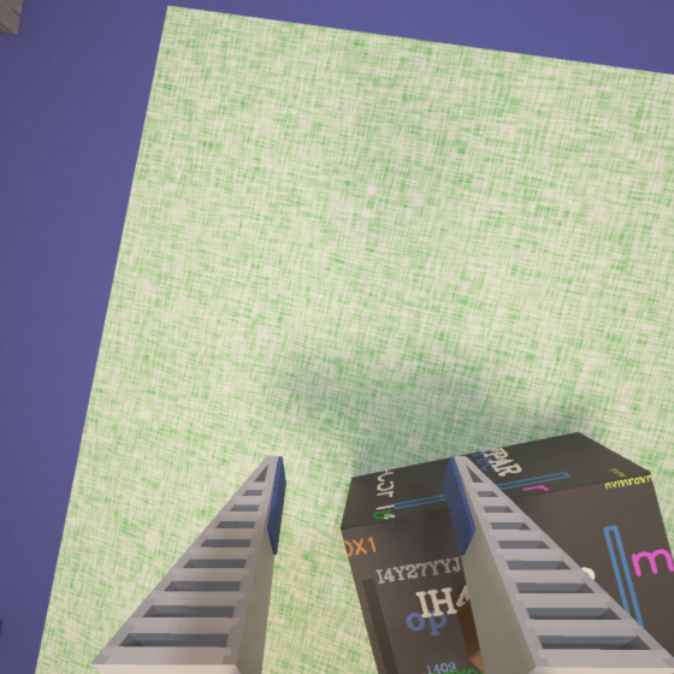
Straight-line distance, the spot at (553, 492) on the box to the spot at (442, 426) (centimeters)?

6.8 centimeters.

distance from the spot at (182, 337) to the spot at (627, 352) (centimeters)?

26.2 centimeters.

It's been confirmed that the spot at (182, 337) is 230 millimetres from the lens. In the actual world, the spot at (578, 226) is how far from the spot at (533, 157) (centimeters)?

4.6 centimeters.

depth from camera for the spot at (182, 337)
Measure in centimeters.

23 centimeters.

